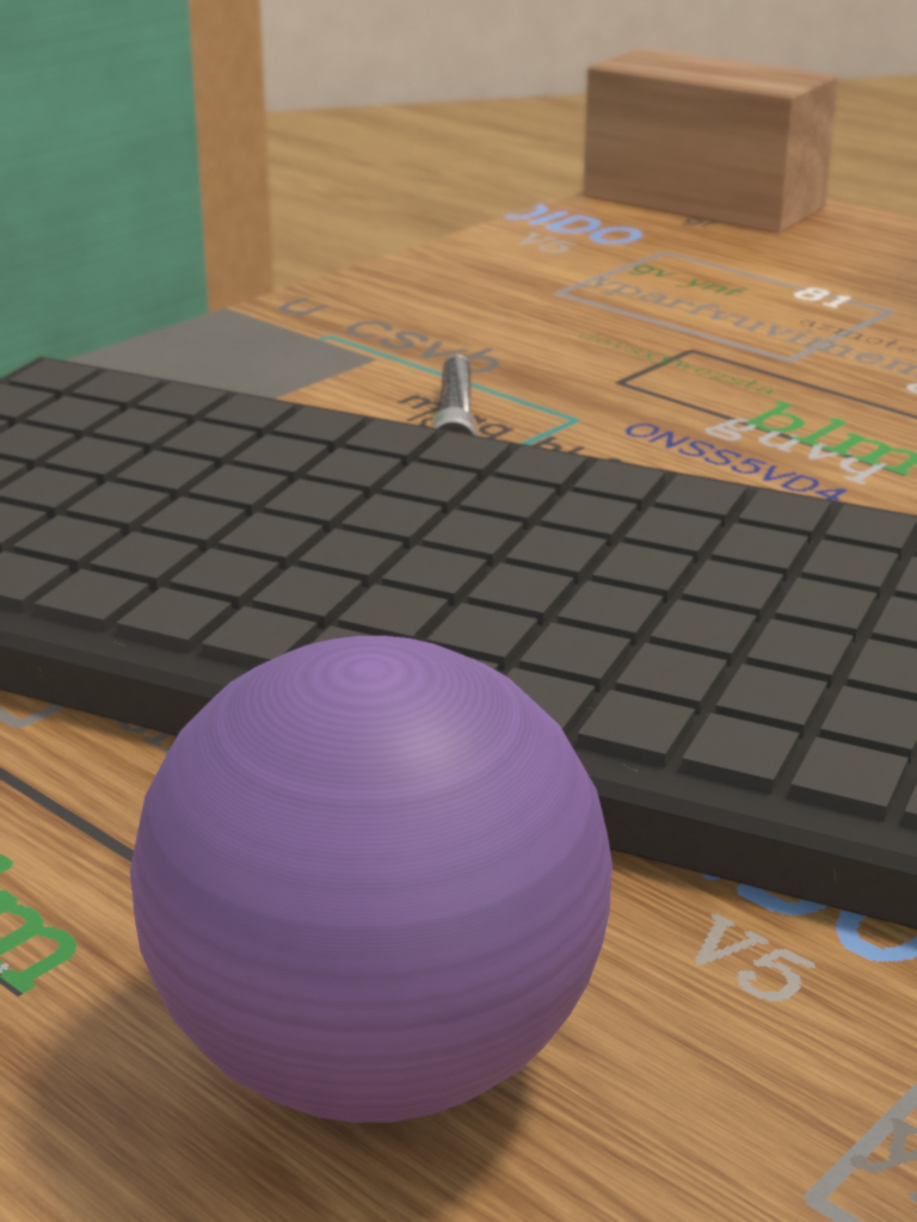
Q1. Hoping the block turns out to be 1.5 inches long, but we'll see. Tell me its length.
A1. Maybe 3.4 inches.

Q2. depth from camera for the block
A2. Maybe 25 inches.

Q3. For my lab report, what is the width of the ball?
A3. Approximately 2.5 inches.

